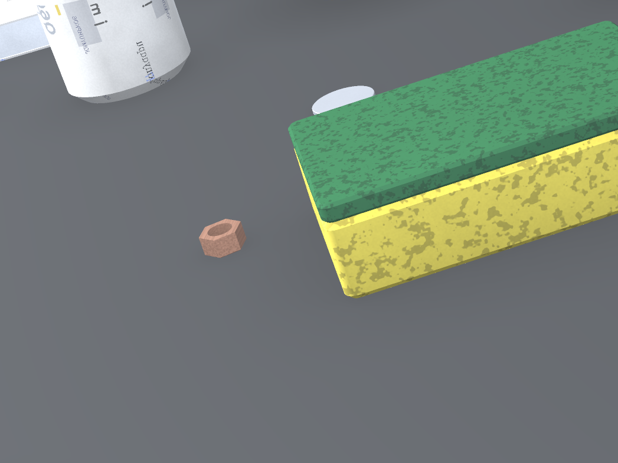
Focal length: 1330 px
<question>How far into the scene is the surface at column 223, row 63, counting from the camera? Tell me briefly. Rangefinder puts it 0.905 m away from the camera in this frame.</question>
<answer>Depth: 0.905 m.</answer>
